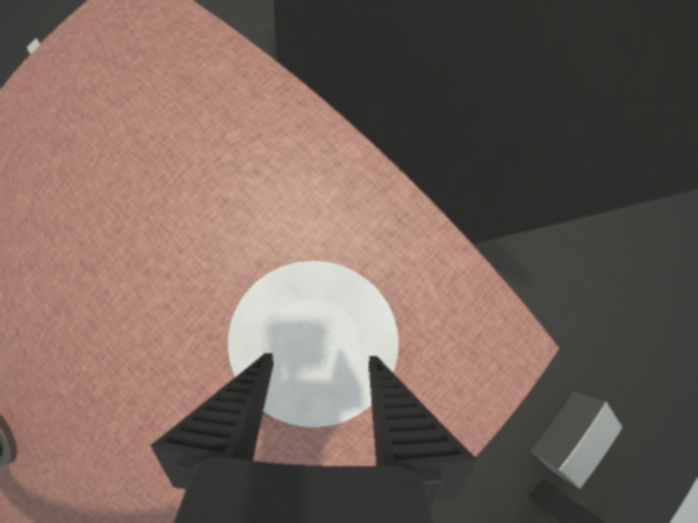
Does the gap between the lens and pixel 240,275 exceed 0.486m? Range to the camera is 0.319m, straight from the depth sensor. No
